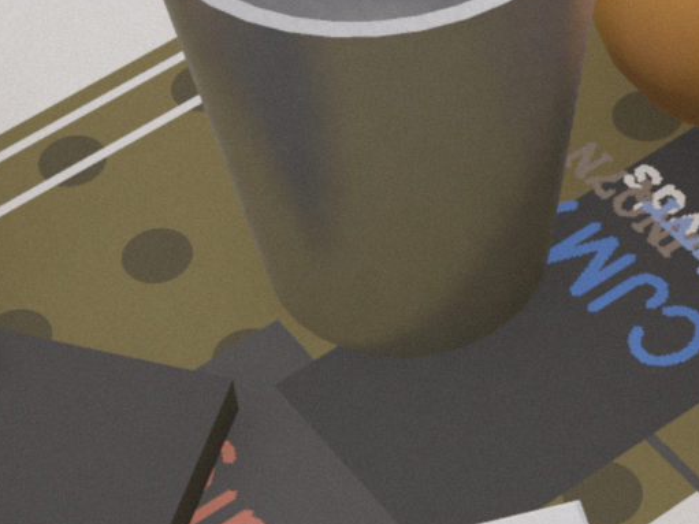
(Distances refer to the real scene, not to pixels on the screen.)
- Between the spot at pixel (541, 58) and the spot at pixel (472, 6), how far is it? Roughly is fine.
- 2 centimetres.
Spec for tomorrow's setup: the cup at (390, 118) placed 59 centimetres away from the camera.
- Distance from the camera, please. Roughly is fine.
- 34 centimetres.
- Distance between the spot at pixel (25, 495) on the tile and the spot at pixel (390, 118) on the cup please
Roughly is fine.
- 9 centimetres.
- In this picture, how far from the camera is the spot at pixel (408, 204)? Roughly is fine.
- 36 centimetres.
